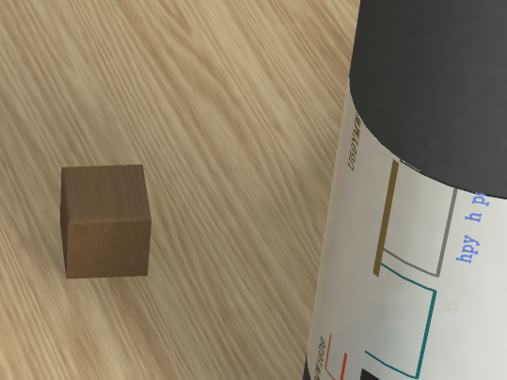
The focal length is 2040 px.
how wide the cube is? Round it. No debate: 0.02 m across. 0.02 m.
